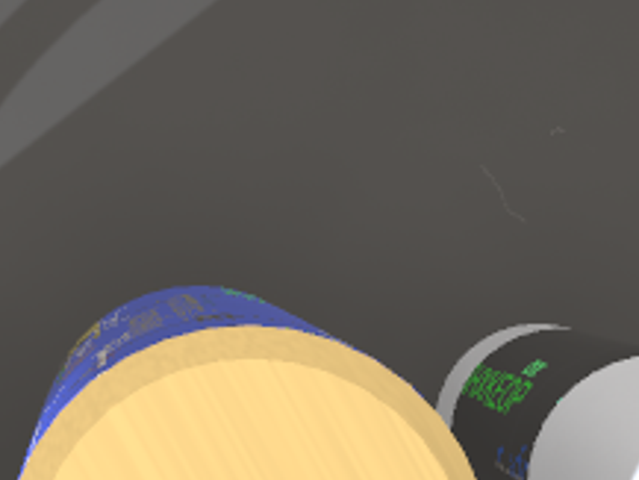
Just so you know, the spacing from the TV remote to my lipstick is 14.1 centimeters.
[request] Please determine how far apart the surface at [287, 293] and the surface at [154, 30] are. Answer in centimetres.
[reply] 6.1
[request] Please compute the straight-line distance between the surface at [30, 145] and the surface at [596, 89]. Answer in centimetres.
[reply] 11.9
